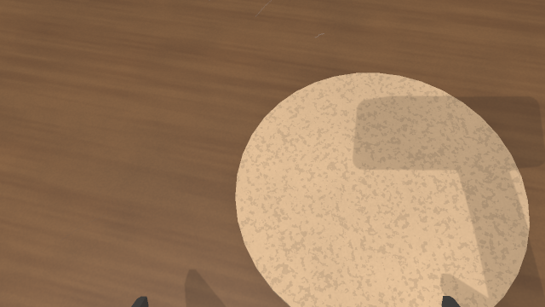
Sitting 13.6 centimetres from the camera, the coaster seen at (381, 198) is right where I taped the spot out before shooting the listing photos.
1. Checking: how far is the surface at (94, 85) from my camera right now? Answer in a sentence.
The camera is 17 centimetres from the surface at (94, 85).
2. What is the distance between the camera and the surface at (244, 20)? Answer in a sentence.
The camera is 18.2 centimetres from the surface at (244, 20).
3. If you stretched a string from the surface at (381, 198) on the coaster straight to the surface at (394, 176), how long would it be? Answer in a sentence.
I get 1 centimetre.
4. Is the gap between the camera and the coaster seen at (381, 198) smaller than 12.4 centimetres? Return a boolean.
false
